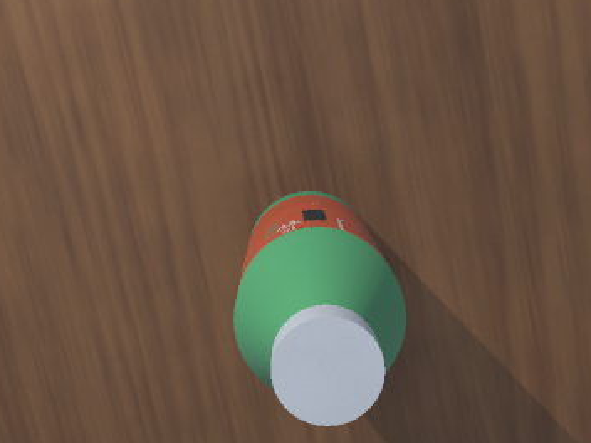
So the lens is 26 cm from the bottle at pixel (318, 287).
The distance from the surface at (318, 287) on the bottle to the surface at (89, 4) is 19.8 cm.
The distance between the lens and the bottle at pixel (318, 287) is 26 cm.
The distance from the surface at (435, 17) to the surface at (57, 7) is 16.2 cm.
